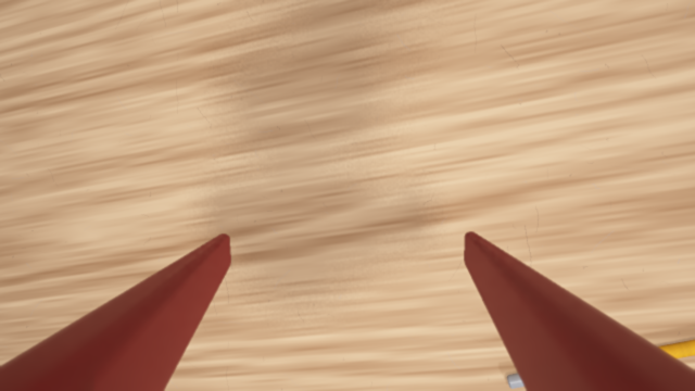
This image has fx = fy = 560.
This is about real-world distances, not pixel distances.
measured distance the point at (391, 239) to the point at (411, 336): 55 millimetres
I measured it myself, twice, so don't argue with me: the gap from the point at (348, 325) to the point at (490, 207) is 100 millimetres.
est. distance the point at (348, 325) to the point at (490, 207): 100 millimetres
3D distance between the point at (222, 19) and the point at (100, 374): 264 millimetres
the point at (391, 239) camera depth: 297 millimetres
